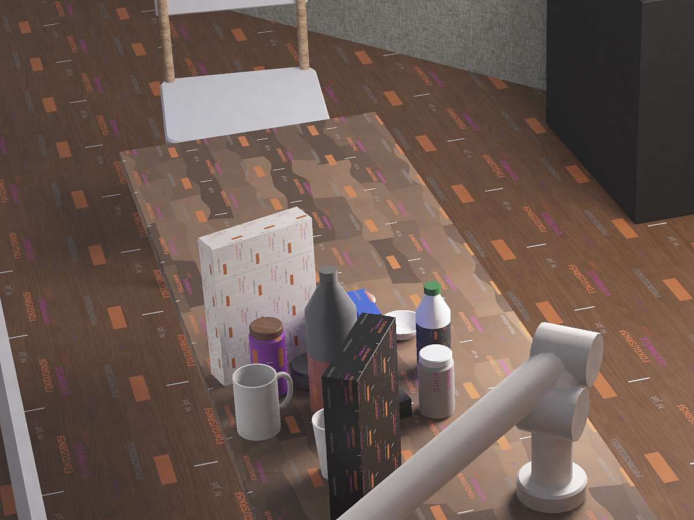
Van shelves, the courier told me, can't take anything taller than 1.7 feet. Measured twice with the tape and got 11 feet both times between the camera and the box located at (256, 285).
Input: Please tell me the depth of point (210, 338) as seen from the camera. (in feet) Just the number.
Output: 11.2
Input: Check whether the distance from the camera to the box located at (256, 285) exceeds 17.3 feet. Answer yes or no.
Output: No
